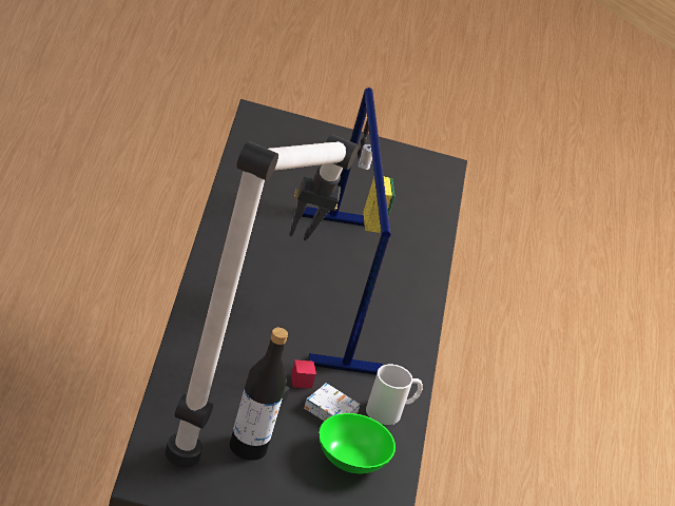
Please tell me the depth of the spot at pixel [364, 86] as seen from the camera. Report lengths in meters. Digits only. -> 7.17
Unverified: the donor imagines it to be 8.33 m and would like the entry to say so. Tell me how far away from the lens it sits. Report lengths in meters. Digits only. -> 7.17
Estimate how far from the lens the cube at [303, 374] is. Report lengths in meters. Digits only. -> 4.42
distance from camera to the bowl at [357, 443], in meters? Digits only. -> 4.33
